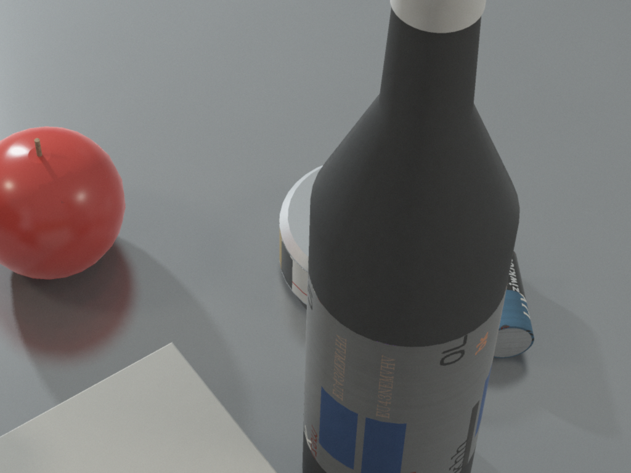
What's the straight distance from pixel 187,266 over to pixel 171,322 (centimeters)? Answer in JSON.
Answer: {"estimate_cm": 3.5}
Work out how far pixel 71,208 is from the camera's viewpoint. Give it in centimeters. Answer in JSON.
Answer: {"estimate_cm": 72.1}
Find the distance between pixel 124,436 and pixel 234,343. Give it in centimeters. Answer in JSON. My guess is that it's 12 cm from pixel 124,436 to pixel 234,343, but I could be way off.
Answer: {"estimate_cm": 12.1}
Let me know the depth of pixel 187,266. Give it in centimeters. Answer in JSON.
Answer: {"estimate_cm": 77.5}
